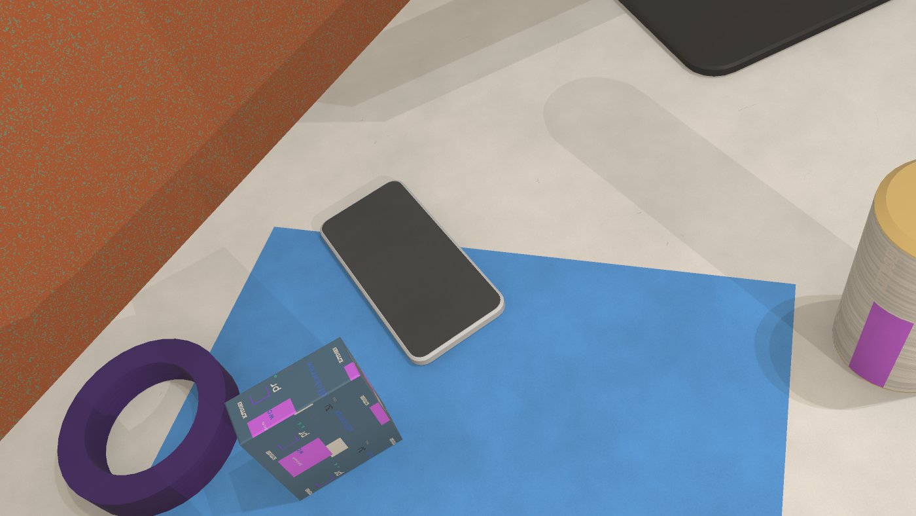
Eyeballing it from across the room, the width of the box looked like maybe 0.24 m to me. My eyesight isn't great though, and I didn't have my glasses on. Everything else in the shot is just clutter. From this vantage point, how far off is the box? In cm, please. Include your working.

Actual span ~ 7.1 cm
Endpoints: (253, 457), (372, 386)
Span in pixels = sqrt((372 - 253)**2 + (457 - 386)**2) = 139 px
Focal length ~ 780 px
Distance = focal length * actual span / span in pixels = 780 * 7.1 / 139 = 39.8 cm
